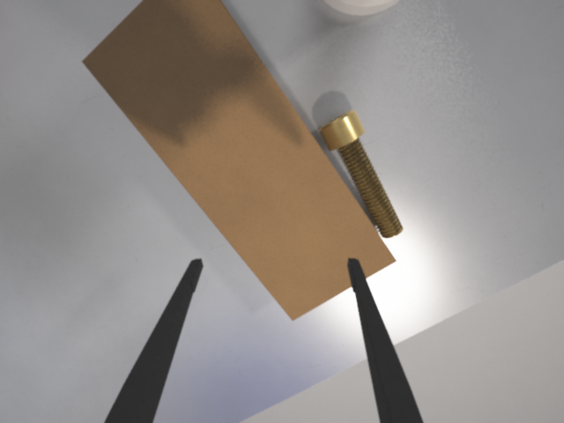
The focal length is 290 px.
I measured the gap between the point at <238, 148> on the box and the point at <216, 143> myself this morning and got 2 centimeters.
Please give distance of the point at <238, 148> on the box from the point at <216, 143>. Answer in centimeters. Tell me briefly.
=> Straight-line distance, the point at <238, 148> on the box to the point at <216, 143>: 2 centimeters.
